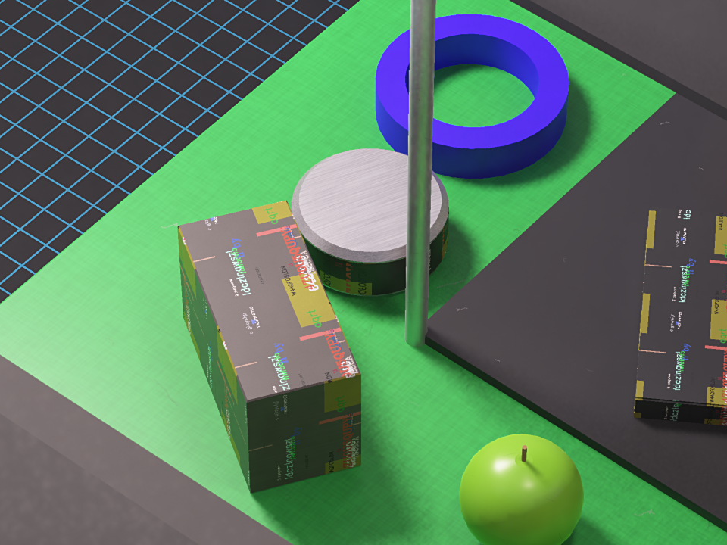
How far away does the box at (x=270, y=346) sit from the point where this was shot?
It's roughly 1.5 m from the lens.
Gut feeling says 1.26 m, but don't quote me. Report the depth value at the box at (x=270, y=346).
The box at (x=270, y=346) sits about 1.5 m away.
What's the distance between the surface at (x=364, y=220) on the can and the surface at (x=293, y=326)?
0.12 m
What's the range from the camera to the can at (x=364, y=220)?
Maybe 1.61 m.
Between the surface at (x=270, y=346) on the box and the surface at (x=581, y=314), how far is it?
That's roughly 0.19 m.
